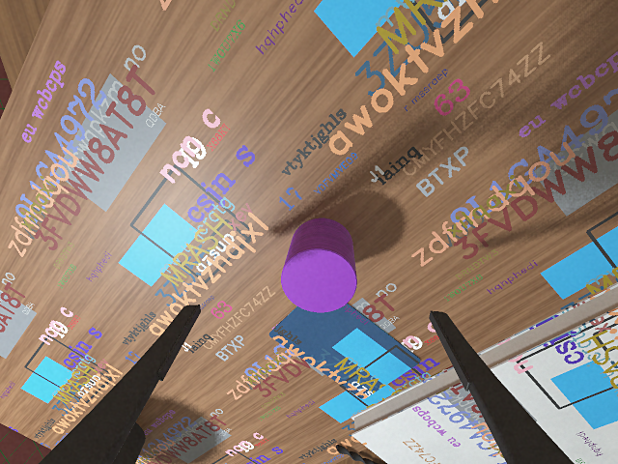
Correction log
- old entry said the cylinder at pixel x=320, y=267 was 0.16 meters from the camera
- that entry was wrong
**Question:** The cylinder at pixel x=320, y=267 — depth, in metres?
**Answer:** roughly 0.128 meters

